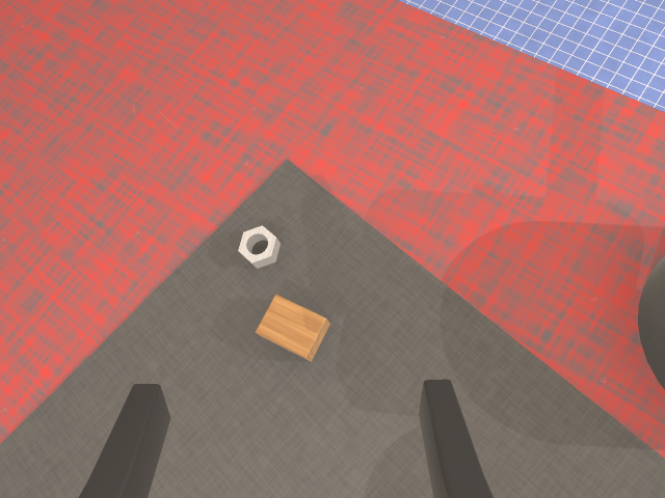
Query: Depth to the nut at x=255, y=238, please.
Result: 280 millimetres
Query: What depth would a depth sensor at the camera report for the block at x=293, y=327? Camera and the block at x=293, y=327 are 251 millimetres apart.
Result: 251 millimetres
